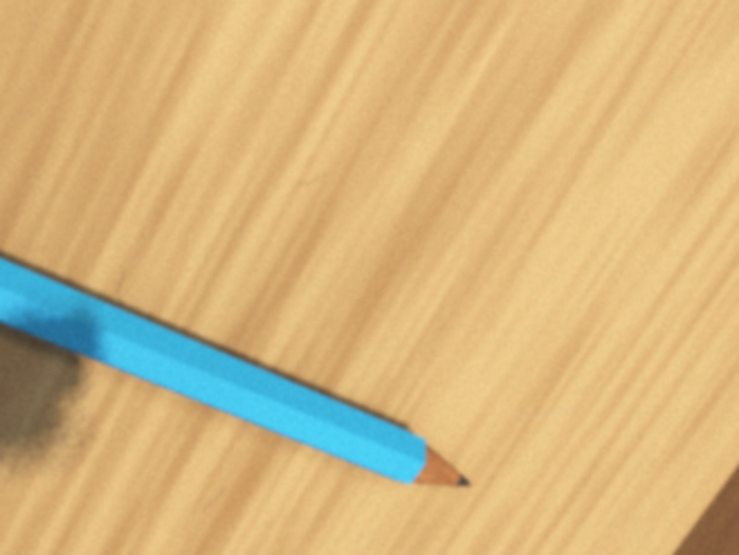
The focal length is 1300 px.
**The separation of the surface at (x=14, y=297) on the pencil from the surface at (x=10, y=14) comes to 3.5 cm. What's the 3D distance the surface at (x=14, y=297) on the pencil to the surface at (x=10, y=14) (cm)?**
Straight line: 3.5 cm.

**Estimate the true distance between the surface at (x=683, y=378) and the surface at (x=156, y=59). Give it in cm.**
10.2 cm

